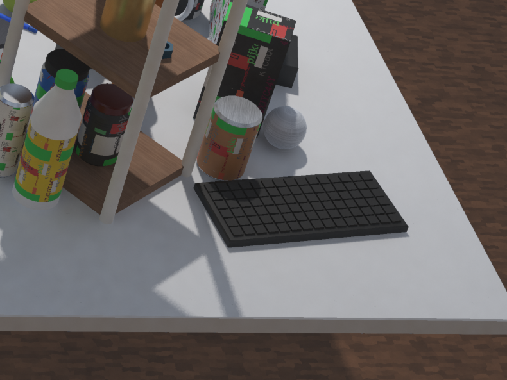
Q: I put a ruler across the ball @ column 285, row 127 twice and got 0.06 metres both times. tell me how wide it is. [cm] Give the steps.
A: Real size ≈ 6.0 cm, as given
No estimate is needed, so the answer is 6.0 cm.
